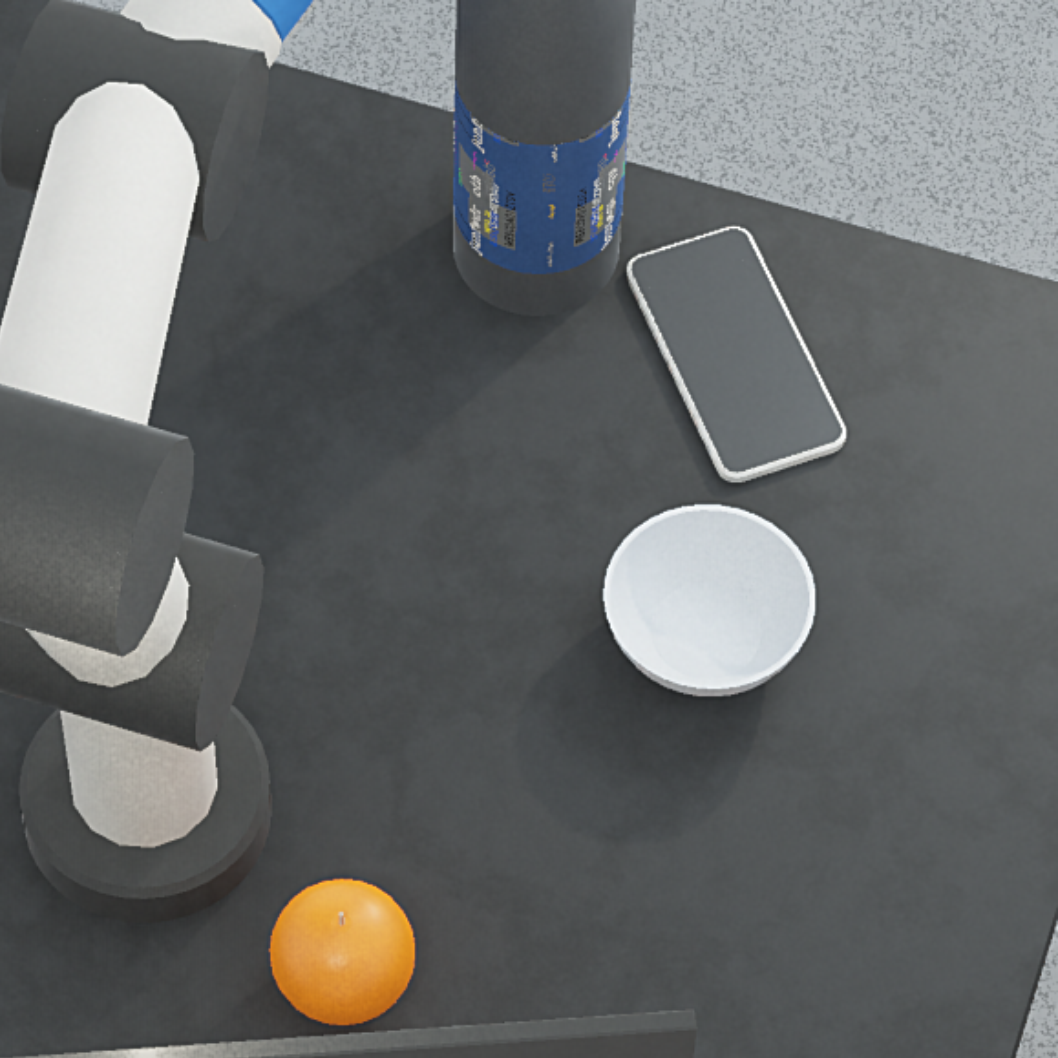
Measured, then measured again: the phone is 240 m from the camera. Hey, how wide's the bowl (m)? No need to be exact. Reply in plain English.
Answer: 0.1 m wide.
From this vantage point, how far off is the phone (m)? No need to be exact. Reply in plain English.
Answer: I think there's been a mix-up: it looks like 2.4 m, not 240 m.
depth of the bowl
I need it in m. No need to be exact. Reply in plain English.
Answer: The depth is 2.3 m.
